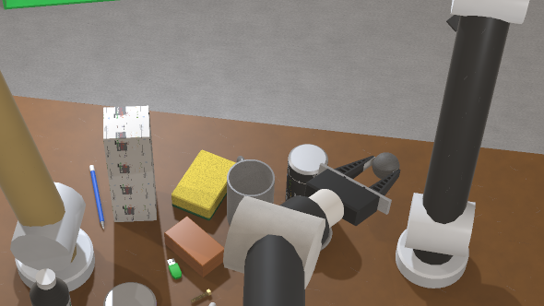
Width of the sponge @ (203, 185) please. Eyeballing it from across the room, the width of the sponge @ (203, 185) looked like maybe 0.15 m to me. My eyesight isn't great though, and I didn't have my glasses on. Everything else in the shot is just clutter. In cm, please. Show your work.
Distance from the camera ~ 200.1 cm
Opposite edges: (184, 176), (226, 193)
Span in the image = sqrt((226 - 184)**2 + (193 - 176)**2) = 45 px
Focal length ~ 1170 px
Real span = distance from the camera * span in the image / focal length = 200.1 * 45 / 1170 = 7.7 cm
